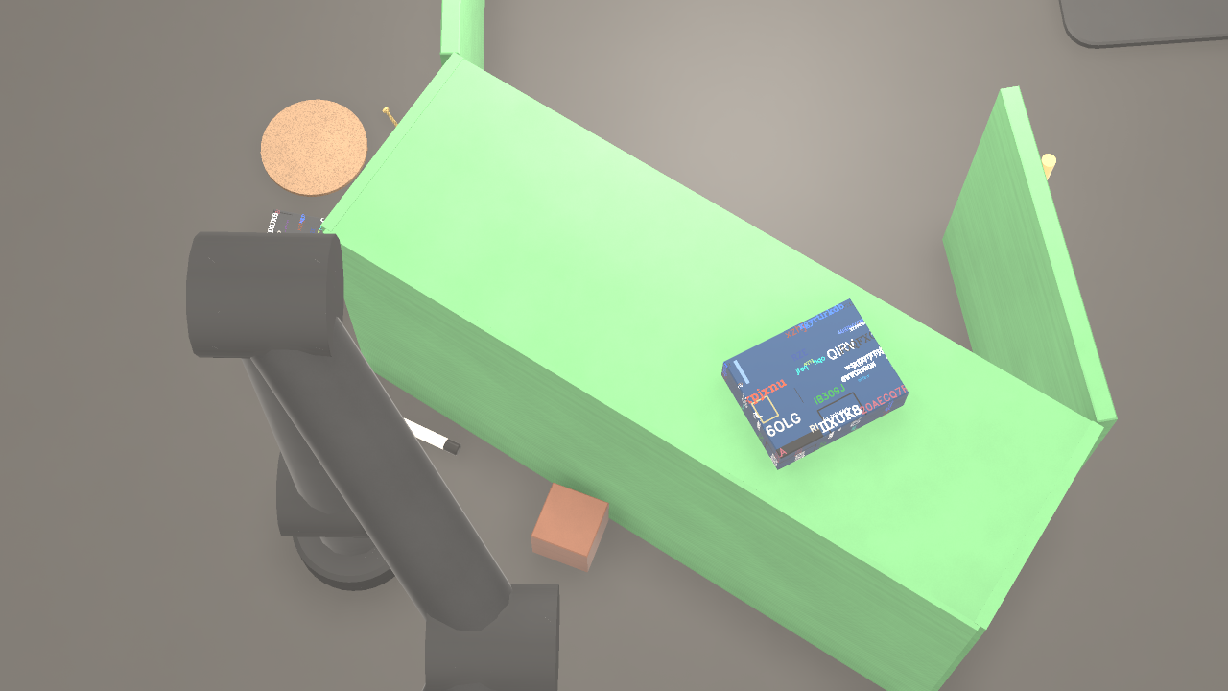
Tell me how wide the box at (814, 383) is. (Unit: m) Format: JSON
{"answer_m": 0.1}
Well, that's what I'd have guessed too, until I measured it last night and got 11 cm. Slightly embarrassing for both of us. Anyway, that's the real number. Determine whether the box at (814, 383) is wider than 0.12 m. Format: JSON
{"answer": false}
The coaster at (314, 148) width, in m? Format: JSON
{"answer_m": 0.1}
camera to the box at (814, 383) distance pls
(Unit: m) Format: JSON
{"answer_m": 1.4}
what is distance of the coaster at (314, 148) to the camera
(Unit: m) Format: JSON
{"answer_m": 1.82}
